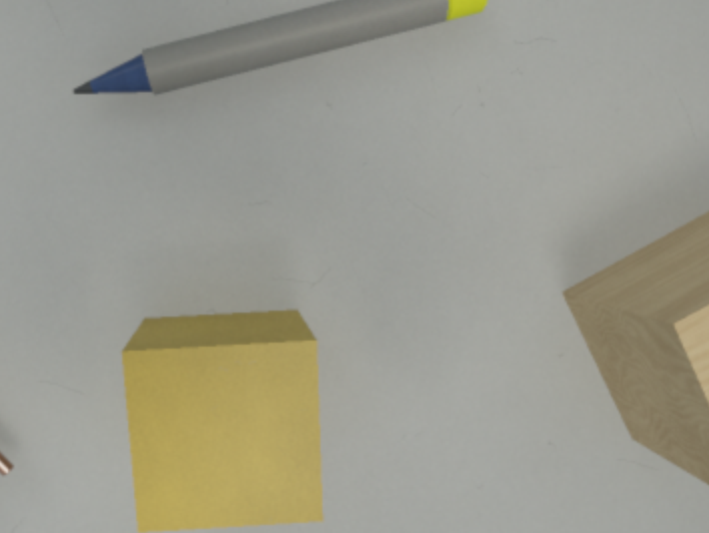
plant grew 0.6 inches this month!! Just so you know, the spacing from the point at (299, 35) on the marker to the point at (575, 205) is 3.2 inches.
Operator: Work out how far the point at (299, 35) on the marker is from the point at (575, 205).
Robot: You said it's 3.2 inches.
